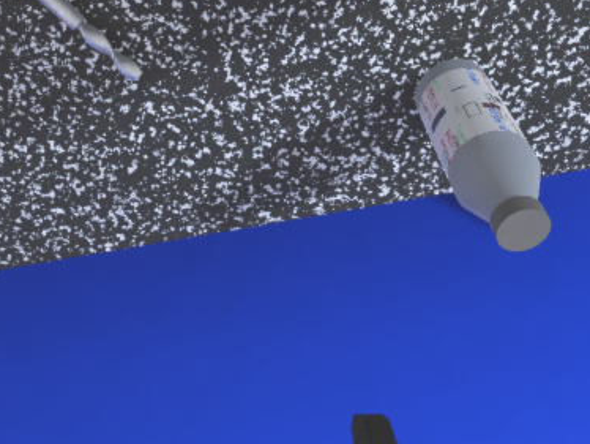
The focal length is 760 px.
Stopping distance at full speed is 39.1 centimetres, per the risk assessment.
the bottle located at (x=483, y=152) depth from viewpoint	46.9 centimetres
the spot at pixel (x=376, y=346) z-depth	82 centimetres
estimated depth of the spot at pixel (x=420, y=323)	83.9 centimetres
